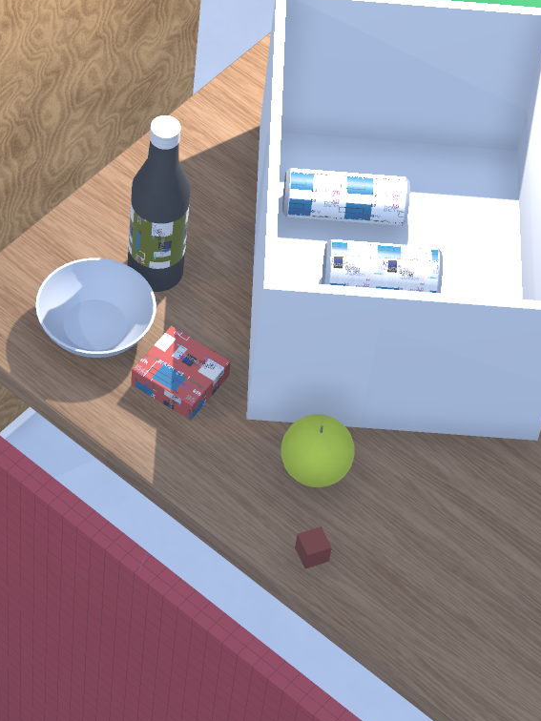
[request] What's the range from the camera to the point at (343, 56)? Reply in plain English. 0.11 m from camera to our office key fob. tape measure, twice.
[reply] Close to 2.66 m.
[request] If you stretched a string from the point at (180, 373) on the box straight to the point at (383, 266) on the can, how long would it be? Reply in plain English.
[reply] Around 0.24 m.
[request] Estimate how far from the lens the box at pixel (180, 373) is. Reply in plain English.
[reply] I'd say 2.52 m.
